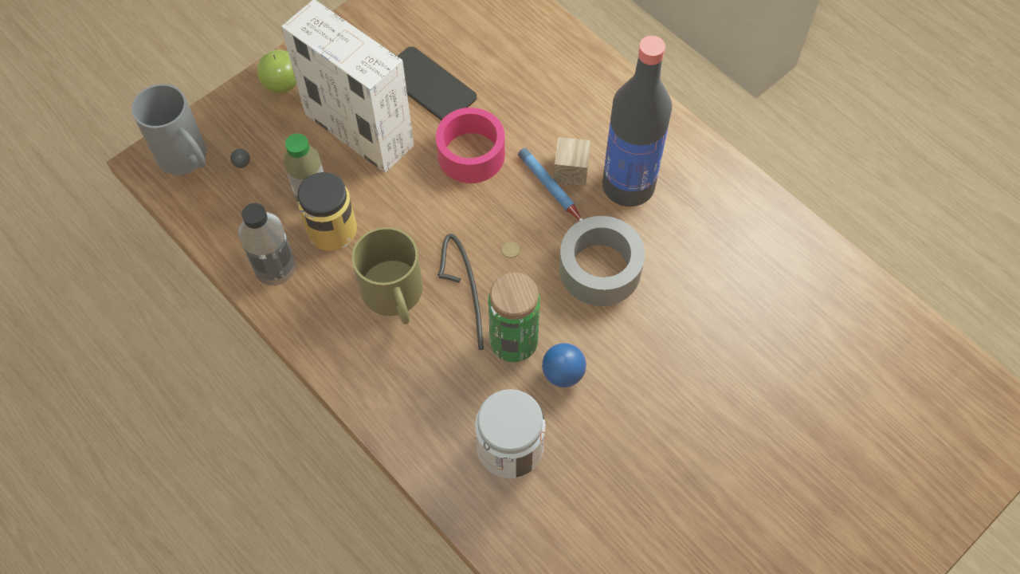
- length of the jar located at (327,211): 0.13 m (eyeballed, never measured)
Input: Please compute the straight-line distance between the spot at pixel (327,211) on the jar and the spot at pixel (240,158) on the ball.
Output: Taking depth into account, the spot at pixel (327,211) on the jar and the spot at pixel (240,158) on the ball are 0.21 m apart.
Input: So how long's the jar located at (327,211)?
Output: The span of the jar located at (327,211) along its longest direction is 0.11 m.
